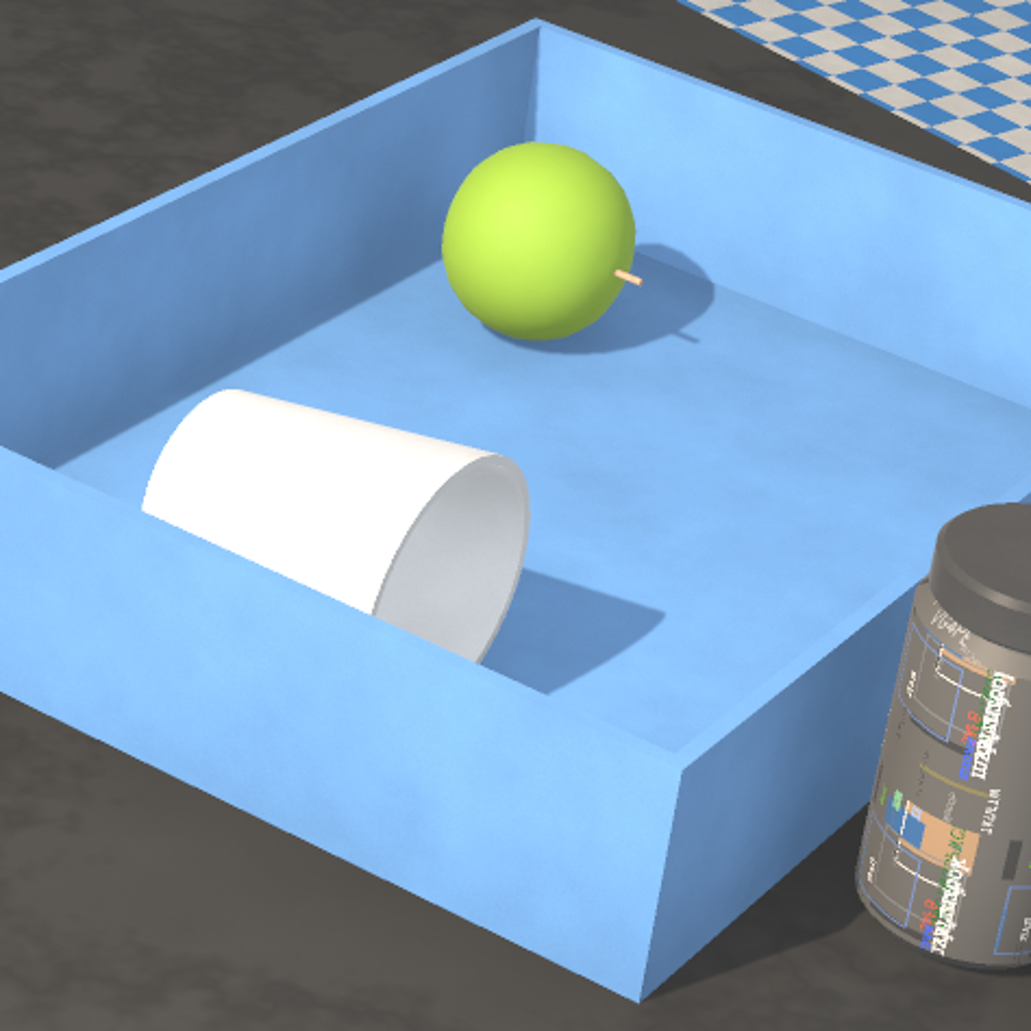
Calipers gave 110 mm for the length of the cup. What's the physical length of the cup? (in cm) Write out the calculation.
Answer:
Real size: about 11.0 cm, as given
No estimate is needed, so the answer is 11.0 cm.
